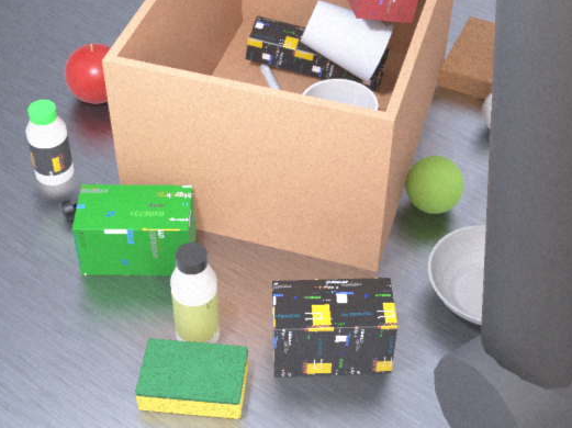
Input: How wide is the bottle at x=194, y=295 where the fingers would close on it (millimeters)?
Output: 43
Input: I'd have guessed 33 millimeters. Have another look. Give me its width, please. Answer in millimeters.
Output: 43
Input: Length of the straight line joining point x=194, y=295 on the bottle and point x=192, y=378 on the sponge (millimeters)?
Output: 79
